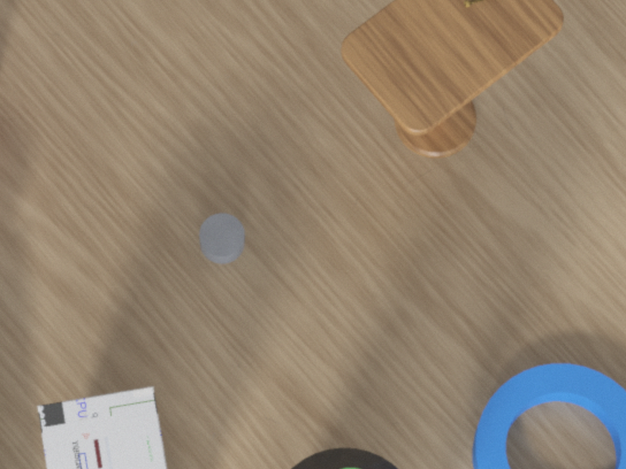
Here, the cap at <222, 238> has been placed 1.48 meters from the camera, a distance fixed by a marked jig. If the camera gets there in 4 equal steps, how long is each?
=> 0.37 meters.
